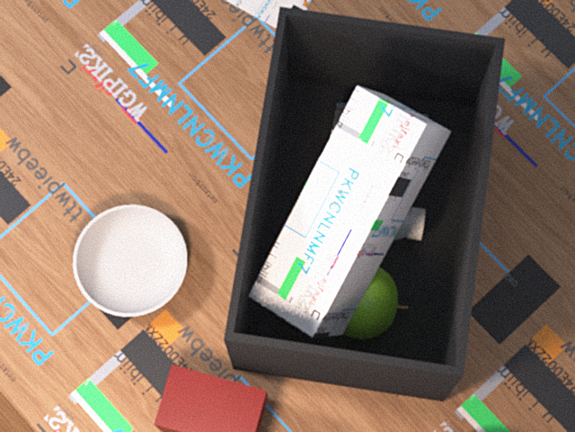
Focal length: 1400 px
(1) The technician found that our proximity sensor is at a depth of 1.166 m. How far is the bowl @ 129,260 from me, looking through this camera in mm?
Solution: Roughly 1351 millimeters from the viewpoint.
